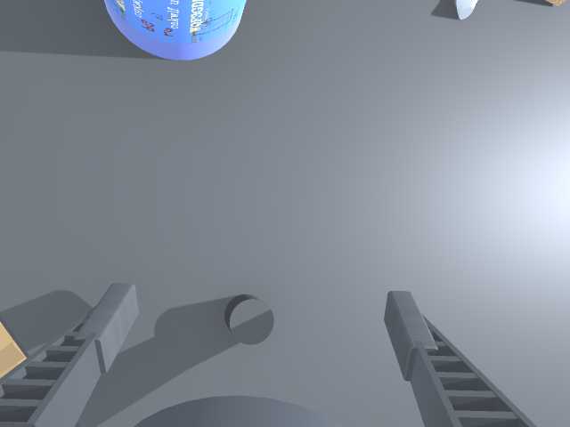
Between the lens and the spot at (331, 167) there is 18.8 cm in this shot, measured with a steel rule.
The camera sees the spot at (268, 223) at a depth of 17.9 cm.
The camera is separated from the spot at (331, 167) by 18.8 cm.
